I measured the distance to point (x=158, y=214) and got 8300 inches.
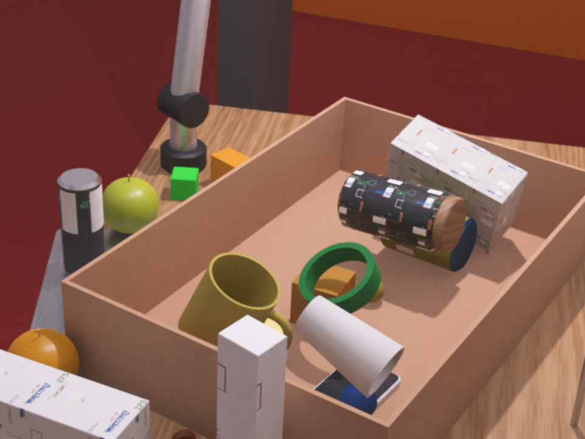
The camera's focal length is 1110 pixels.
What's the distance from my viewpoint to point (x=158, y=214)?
Roughly 61 inches. The 8300 inches figure must have the wrong number or unit.

